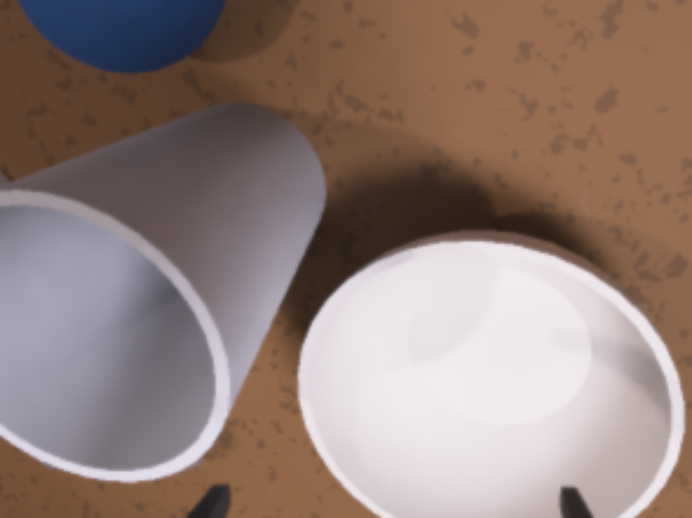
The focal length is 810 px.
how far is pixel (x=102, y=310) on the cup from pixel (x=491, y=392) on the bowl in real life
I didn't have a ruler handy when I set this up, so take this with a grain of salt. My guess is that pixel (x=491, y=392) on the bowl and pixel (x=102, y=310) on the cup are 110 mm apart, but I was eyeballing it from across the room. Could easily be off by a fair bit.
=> 123 mm
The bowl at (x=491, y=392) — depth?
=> 263 mm
